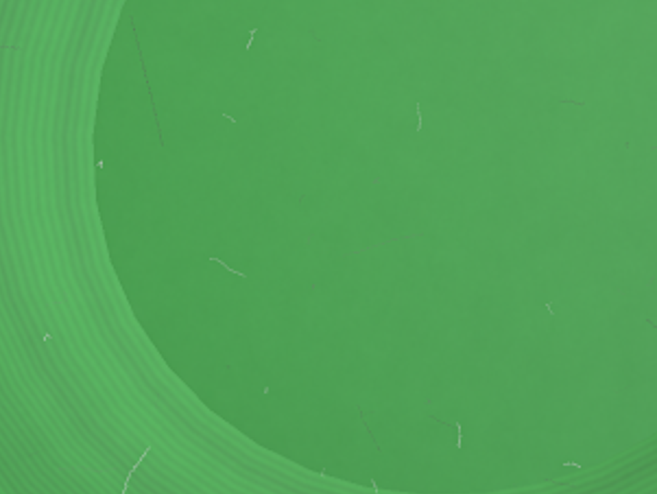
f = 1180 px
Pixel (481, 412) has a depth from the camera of 26 cm.
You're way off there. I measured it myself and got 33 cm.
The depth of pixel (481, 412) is 33 cm.
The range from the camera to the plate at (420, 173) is 31 cm.
